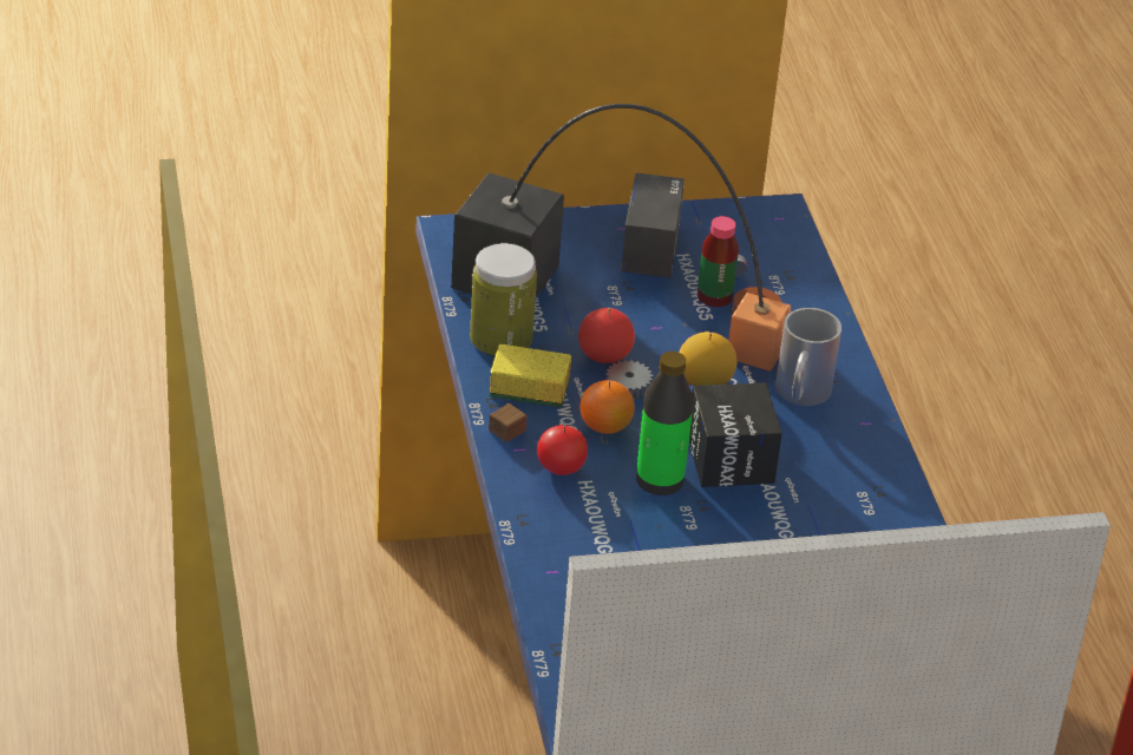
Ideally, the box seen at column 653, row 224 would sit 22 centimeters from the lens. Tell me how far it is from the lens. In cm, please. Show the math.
Real span ≈ 6.5 cm
Endpoints: (627, 222), (677, 228)
Apparent span = √((677 - 627)² + (228 - 222)²) = 50 px
Focal length ≈ 2790 px
Distance from the camera = focal length × real span / apparent span = 2790 × 6.5 / 50 = 362.7 cm
